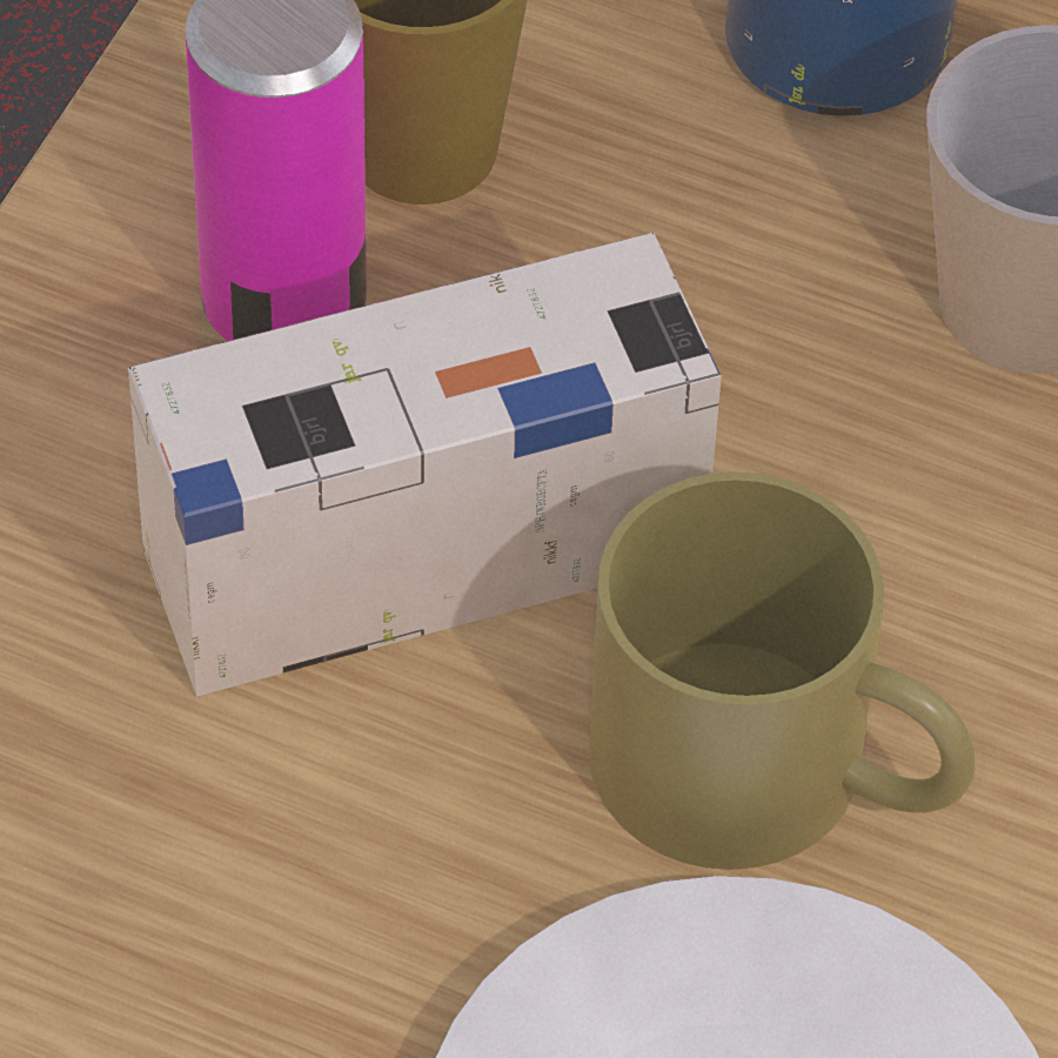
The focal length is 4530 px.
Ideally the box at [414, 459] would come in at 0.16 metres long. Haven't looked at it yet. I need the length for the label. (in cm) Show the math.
Depth ≈ 134.9 cm
Endpoints: (142, 537), (720, 381)
Span in pixels = √((720 - 142)² + (537 - 381)²) = 599 px
Actual span = depth × span in pixels / focal length = 134.9 × 599 / 4530 = 17.8 cm
